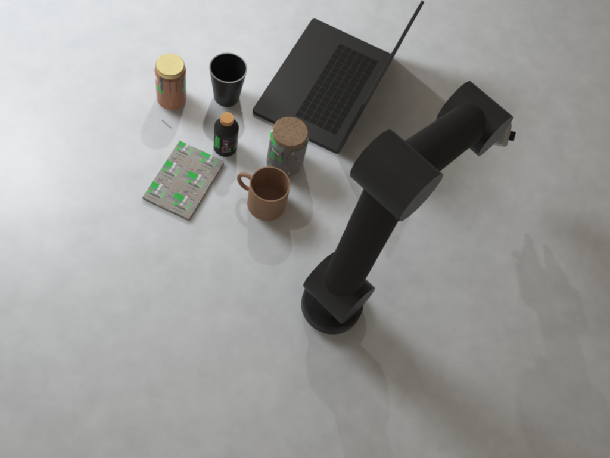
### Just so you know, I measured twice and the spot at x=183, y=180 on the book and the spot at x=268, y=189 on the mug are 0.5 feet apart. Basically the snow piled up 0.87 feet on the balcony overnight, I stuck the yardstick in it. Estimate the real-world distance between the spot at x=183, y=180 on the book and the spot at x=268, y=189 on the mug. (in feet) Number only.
0.5

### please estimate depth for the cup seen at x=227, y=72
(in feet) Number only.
4.8

